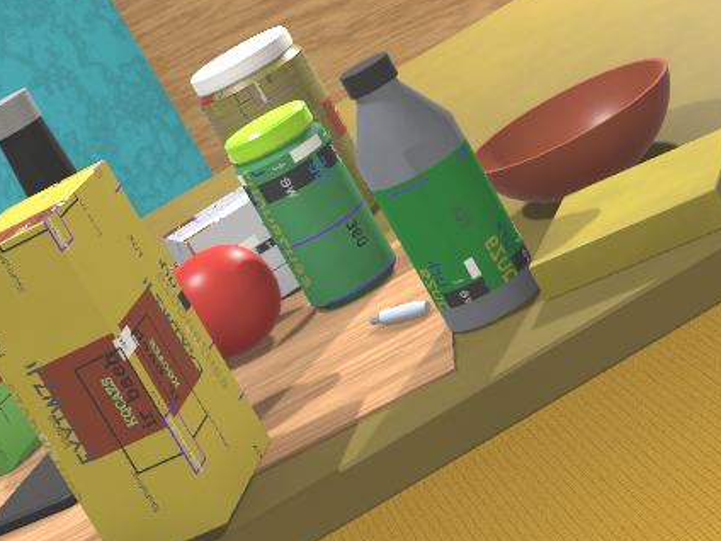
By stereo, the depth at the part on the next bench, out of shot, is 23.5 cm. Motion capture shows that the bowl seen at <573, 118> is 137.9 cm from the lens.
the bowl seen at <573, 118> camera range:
137.9 cm
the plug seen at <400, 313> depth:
124.3 cm
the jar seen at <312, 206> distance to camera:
132.7 cm
